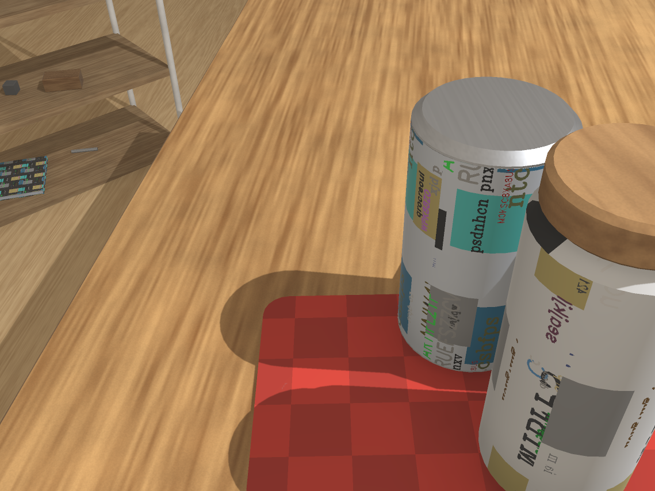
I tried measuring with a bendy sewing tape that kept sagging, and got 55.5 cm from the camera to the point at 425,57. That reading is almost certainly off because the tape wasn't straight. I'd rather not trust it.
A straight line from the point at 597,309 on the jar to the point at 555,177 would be 3.9 cm long.
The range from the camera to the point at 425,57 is 58.1 cm.
